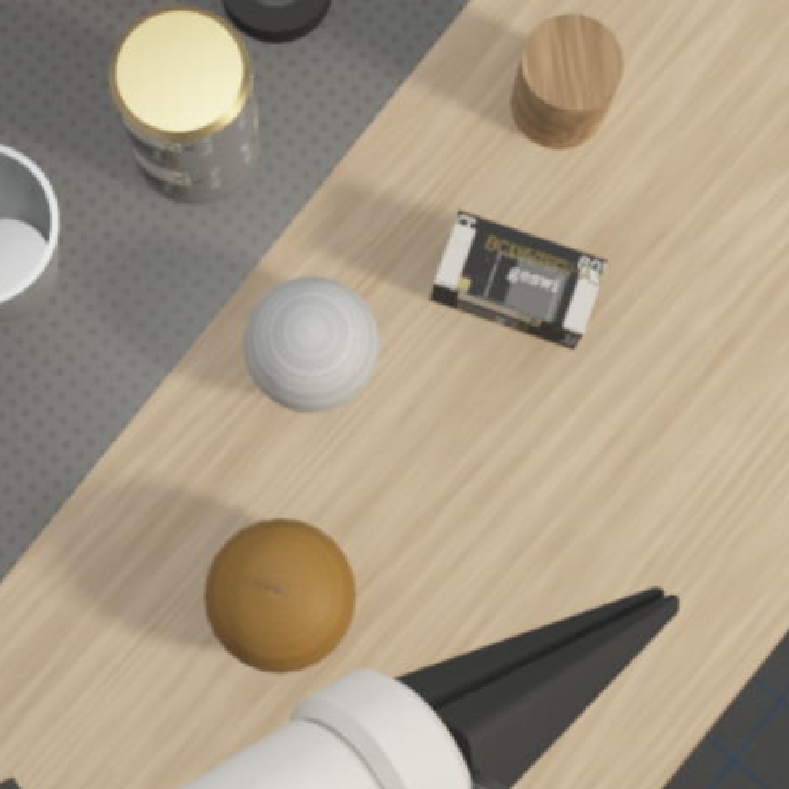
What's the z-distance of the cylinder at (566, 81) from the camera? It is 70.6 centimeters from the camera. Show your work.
Depth = 70.6 cm (given)
There's nothing to calculate: the depth is 70.6 cm.
